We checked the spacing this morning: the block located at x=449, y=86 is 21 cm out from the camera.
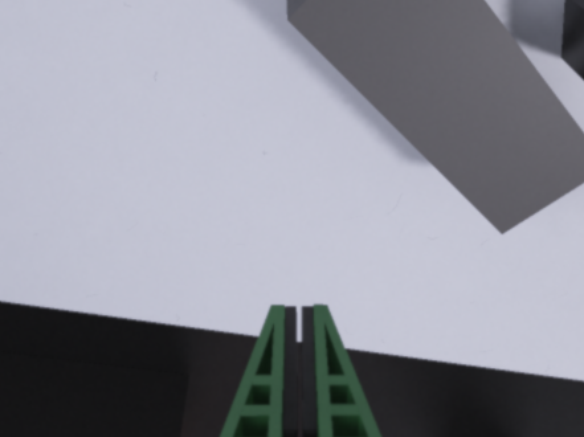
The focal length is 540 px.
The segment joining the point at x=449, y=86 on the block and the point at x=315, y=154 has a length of 9.4 cm.
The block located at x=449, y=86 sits 21 cm from the camera.
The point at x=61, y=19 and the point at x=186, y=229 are 12.9 cm apart.
